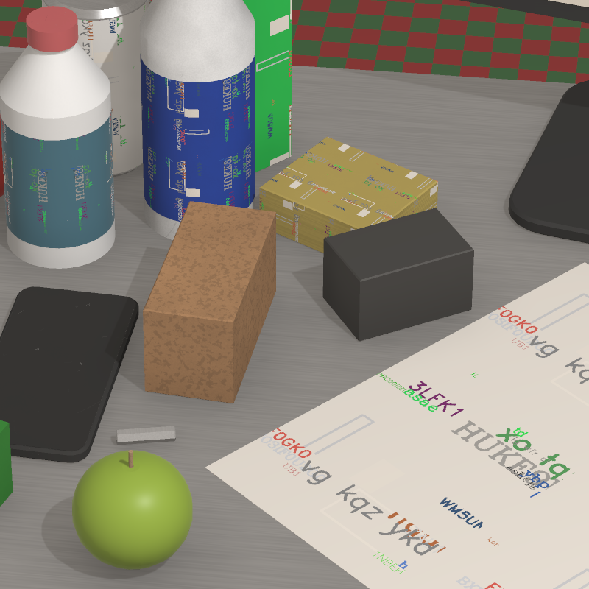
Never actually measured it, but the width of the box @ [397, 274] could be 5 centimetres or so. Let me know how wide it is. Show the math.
Depth ≈ 198.3 cm
Opposite edges: (384, 221), (412, 326)
Apparent span = √((412 − 384)² + (326 − 221)²) = 109 px
Focal length ≈ 3400 px
Physical span = depth × apparent span ÷ focal length = 198.3 × 109 ÷ 3400 = 6.4 cm
